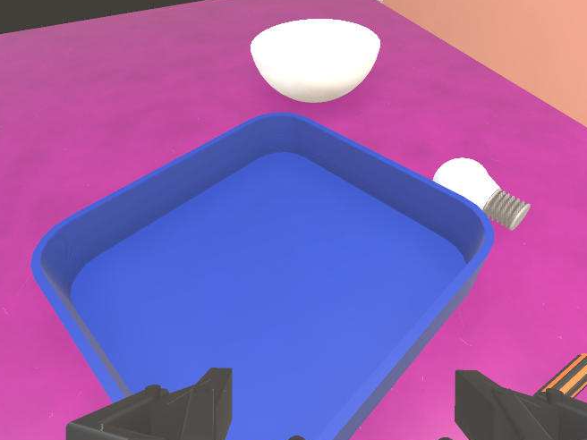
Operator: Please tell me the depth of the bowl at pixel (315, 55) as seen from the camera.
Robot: The range from the camera to the bowl at pixel (315, 55) is 53.7cm.
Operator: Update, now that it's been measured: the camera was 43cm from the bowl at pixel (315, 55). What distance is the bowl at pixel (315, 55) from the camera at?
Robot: Relative to the camera, the bowl at pixel (315, 55) sits at a depth of 43cm.
